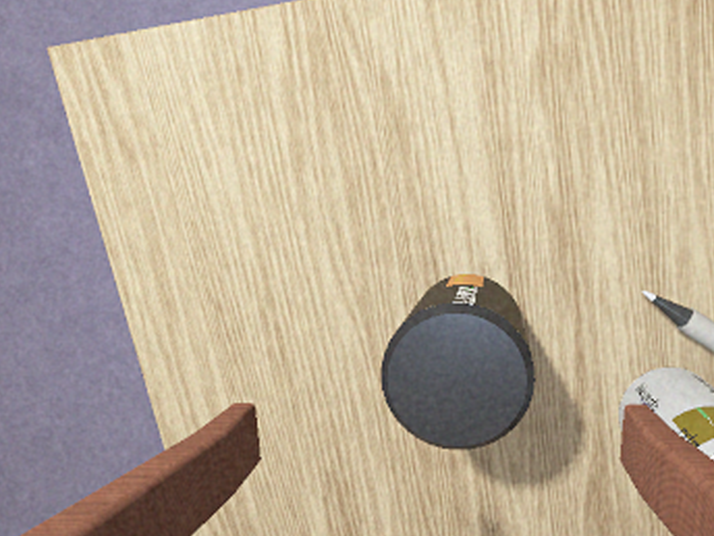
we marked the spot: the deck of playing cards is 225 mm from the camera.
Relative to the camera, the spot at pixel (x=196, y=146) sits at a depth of 371 mm.
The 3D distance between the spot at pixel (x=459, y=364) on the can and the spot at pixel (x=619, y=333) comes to 150 mm.
